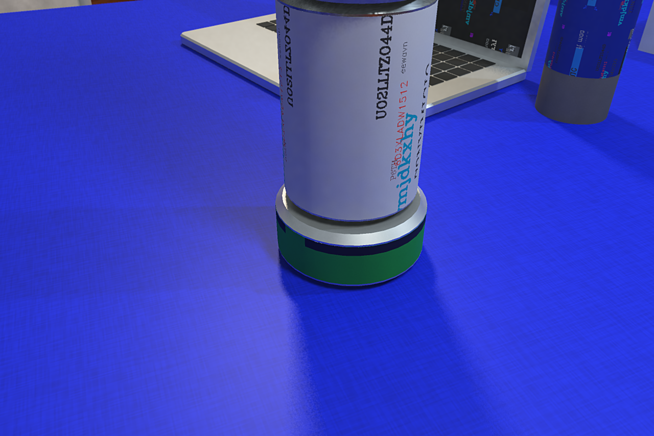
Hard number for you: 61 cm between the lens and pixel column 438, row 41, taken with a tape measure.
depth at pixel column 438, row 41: 61 cm
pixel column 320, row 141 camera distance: 26 cm
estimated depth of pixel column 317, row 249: 28.5 cm
